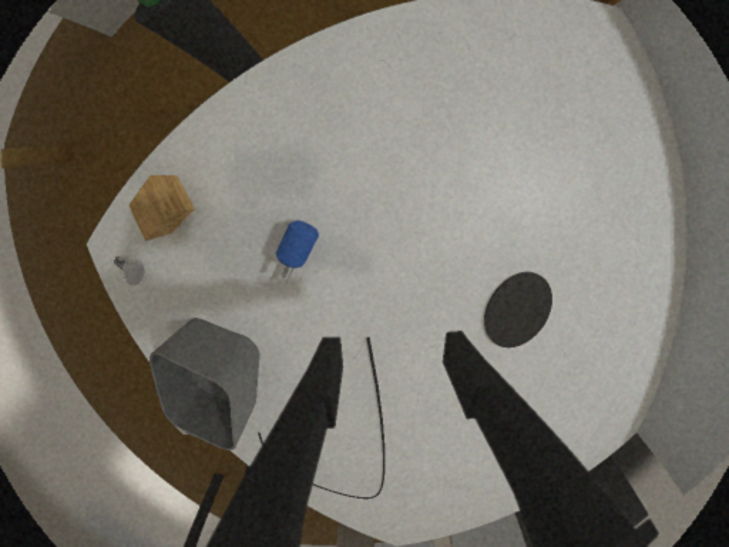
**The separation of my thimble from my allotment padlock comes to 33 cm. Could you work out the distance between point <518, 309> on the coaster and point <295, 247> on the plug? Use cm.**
23 cm.

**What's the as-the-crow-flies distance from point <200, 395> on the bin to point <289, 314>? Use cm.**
19.7 cm.

